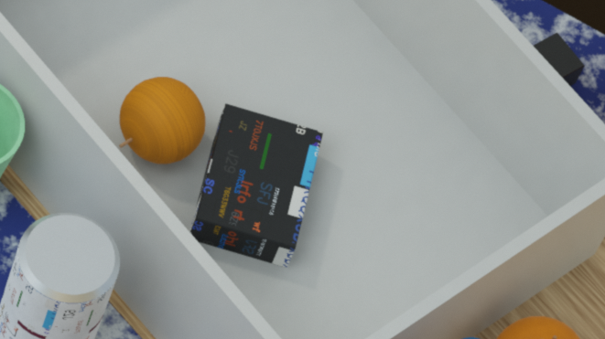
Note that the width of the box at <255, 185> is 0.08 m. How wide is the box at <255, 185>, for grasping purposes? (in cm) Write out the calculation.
True size ~ 8.0 cm, as given
There's nothing to calculate: the width is 8.0 cm.
